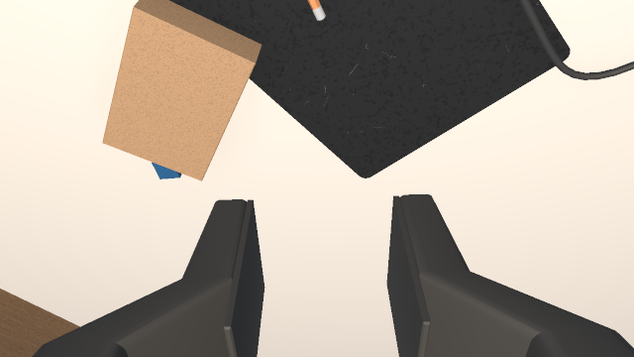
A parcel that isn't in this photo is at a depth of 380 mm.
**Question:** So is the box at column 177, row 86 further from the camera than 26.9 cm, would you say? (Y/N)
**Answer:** Y.

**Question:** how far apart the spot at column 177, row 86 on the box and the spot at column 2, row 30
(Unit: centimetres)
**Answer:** About 15.5 cm.

